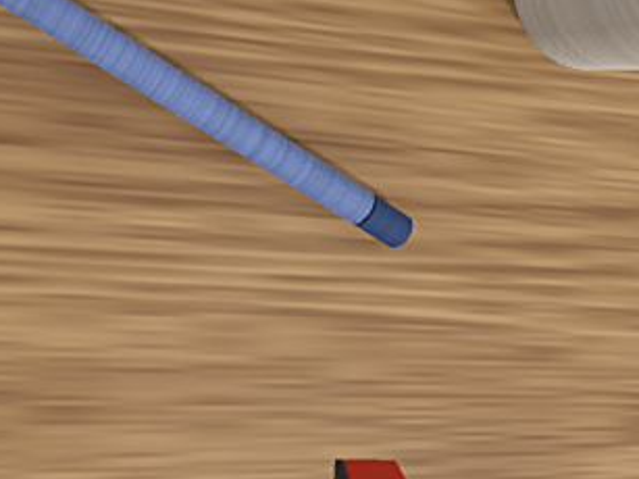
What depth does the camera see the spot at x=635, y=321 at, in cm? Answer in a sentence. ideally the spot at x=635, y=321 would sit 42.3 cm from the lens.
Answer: The distance from the camera to the spot at x=635, y=321 is 30.1 cm.
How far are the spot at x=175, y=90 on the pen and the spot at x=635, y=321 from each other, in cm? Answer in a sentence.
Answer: Measured point to point, the spot at x=175, y=90 on the pen and the spot at x=635, y=321 are 15.6 cm apart.
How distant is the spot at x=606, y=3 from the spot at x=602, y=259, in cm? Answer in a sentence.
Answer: A string stretched from the spot at x=602, y=259 to the spot at x=606, y=3 would measure 8.1 cm.
